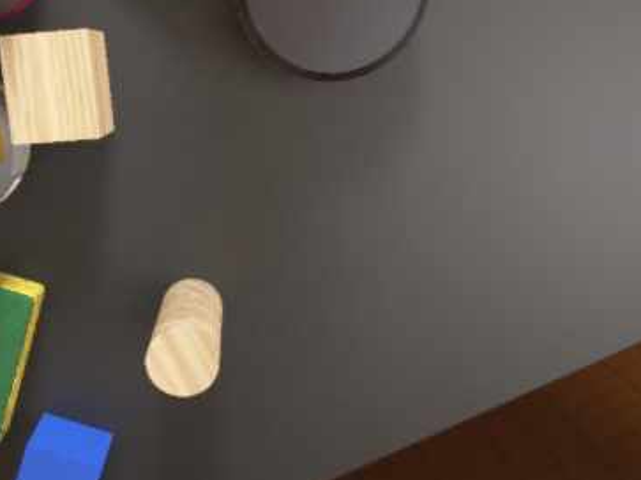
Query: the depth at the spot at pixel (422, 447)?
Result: 964 mm.
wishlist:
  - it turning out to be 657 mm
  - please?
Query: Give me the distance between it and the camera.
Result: 964 mm.
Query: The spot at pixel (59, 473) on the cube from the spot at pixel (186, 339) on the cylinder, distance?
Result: 116 mm.
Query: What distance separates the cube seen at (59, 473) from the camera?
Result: 393 mm.
